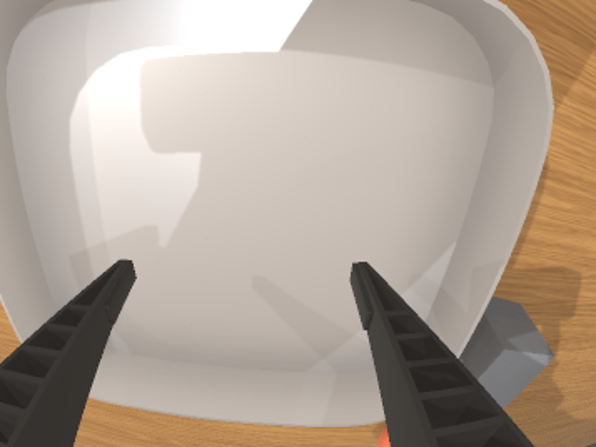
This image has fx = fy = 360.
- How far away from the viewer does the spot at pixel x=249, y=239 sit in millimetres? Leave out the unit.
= 161
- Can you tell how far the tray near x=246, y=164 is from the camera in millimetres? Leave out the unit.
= 144
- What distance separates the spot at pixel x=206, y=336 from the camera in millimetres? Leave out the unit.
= 190
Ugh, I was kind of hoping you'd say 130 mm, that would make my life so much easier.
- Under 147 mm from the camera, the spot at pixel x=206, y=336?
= no
